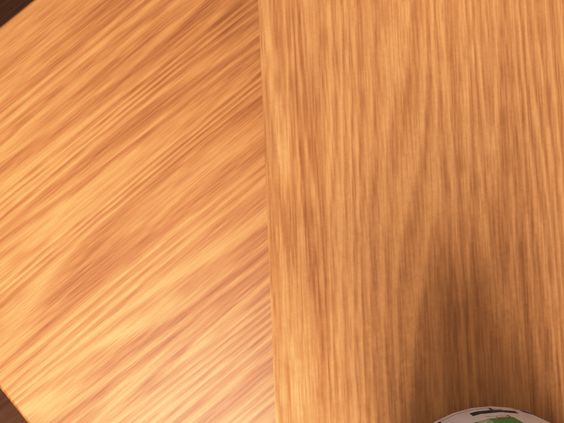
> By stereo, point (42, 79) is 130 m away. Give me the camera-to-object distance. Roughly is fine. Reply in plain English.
It looks closer to 1.03 m, so I'd double-check that 130 m.
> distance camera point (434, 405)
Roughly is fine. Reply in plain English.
That's 0.41 m.
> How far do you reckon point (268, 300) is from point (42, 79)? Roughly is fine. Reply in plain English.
About 0.27 m, straight-line.
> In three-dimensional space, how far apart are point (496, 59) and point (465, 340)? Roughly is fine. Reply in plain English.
~0.1 m
